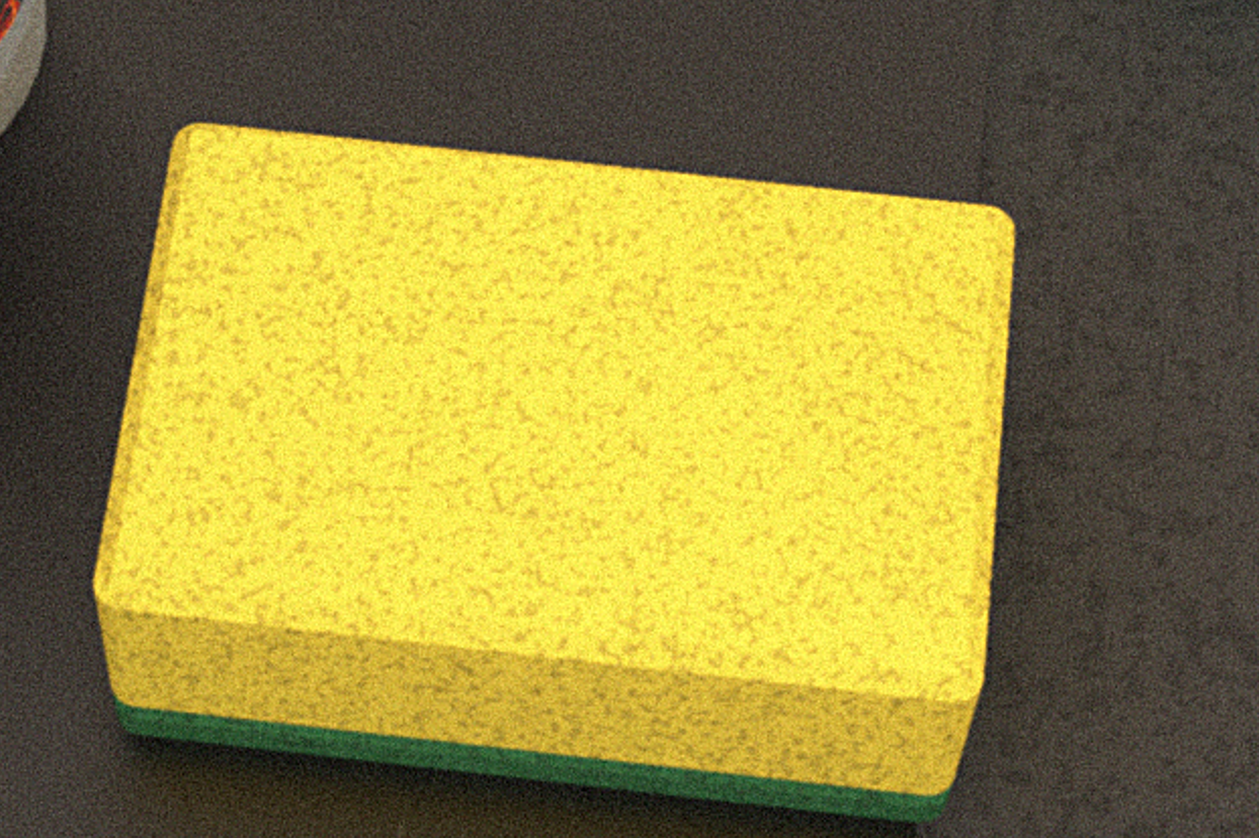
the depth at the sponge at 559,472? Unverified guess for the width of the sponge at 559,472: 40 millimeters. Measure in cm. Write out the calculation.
Physical span: about 8.6 cm
Opposite edges: (123, 426), (993, 518)
Span in the image = sqrt((993 - 123)^2 + (518 - 426)^2) = 875 px
Focal length: about 3870 px
Distance = focal length * physical span / span in the image = 3870 * 8.6 / 875 = 38.0 cm
